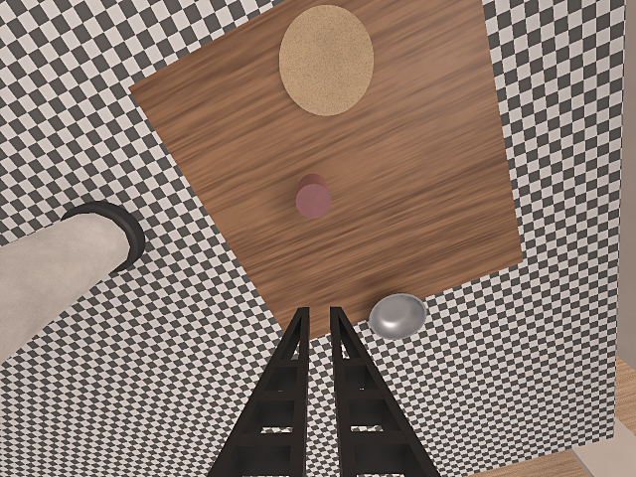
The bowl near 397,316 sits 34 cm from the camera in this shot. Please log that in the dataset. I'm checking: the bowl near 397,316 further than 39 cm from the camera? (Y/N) N
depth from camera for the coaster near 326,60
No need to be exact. approximately 23 cm
